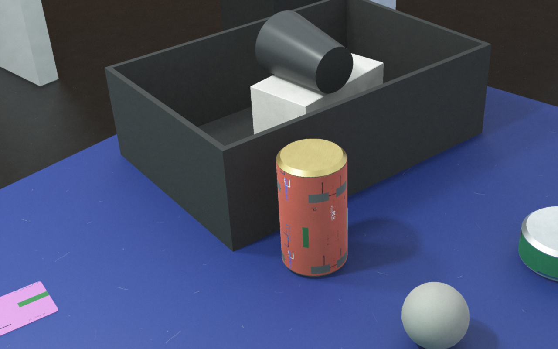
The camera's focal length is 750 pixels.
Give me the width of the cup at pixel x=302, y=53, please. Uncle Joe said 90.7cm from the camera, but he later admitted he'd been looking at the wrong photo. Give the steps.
Distance from the camera ≈ 88.4 cm
Endpoints: (287, 78), (321, 30)
Size in pixels = √((321 − 287)² + (78 − 30)²) = 59 px
True size = distance from the camera × size in pixels ÷ focal length = 88.4 × 59 ÷ 750 = 7.0 cm
